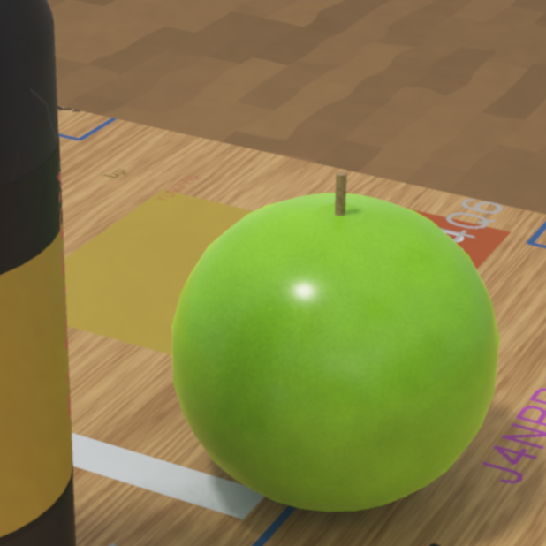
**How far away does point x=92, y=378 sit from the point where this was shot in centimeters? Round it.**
48cm

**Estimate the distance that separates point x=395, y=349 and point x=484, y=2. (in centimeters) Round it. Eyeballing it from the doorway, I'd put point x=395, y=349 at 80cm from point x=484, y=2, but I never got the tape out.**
238cm

